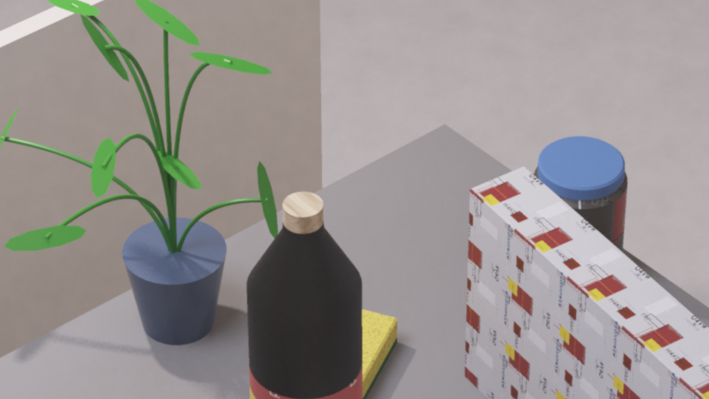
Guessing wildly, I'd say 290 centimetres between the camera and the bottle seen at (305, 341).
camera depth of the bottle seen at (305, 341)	214 centimetres
